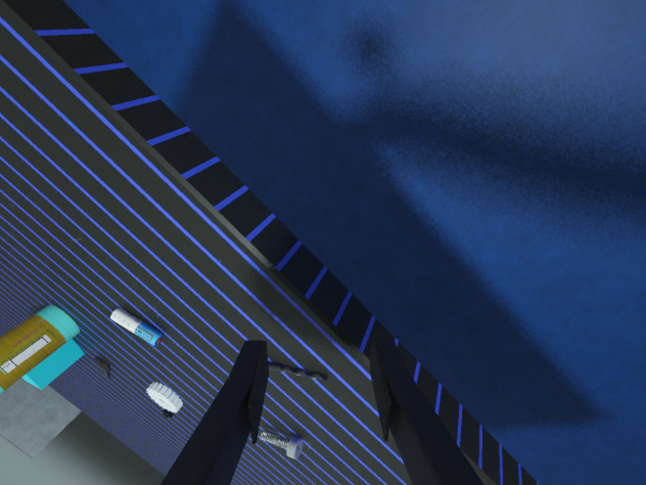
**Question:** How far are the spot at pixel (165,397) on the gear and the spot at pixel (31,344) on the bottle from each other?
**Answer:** 13.6cm.

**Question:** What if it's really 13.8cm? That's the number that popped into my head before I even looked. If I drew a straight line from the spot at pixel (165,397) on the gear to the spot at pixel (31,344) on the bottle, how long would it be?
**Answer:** 13.6cm.

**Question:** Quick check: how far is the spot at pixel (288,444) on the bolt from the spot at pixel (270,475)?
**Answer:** 15.2cm.

